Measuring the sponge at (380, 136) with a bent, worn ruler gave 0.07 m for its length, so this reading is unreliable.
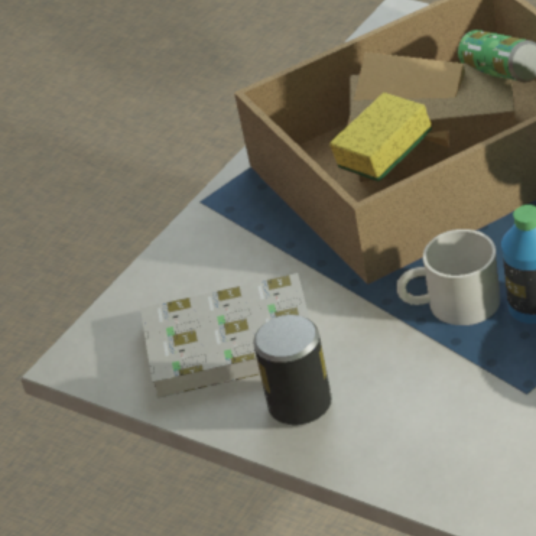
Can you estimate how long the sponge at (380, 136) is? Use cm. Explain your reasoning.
Depth ≈ 245.9 cm
Opposite edges: (347, 169), (414, 103)
Size in pixels = √((414 - 347)² + (169 - 103)²) = 94 px
Focal length ≈ 2000 px
True size = depth × size in pixels / focal length = 245.9 × 94 / 2000 = 11.6 cm
